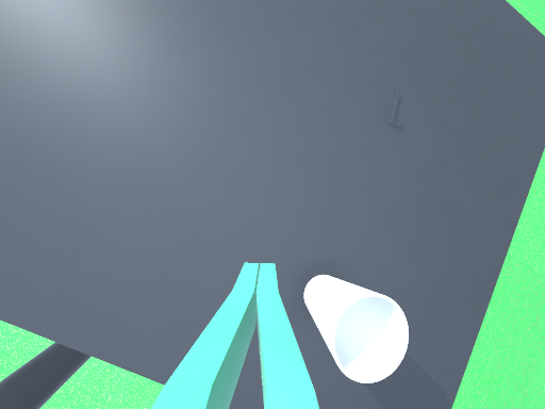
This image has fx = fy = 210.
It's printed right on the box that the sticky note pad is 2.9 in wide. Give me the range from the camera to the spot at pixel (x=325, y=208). Somewhere near 12.4 in.
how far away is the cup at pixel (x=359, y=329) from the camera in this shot The camera is 10.1 in from the cup at pixel (x=359, y=329).
